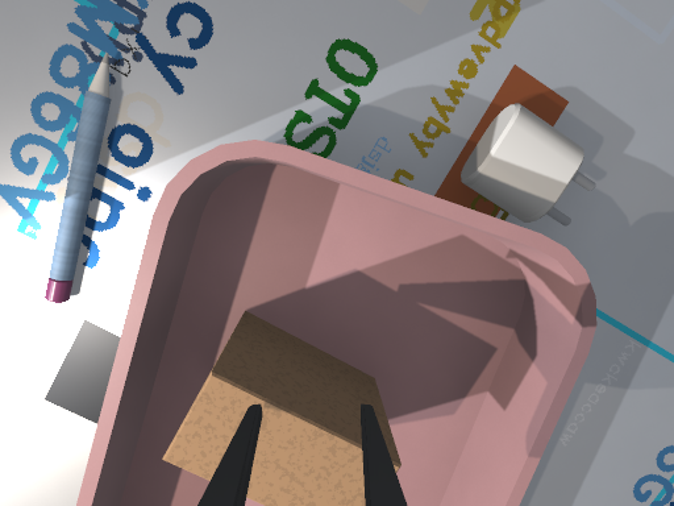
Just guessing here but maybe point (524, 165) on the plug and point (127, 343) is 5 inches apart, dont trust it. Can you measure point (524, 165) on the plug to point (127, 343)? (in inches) 6.9 inches
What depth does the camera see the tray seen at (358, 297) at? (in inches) 7.7 inches
